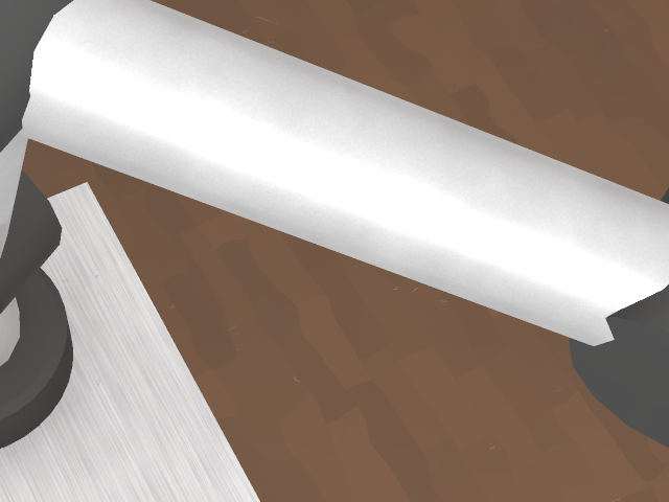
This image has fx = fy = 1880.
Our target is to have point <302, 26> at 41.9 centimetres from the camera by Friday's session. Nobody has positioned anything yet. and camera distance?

Approximately 202.3 centimetres

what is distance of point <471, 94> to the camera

Approximately 197.7 centimetres

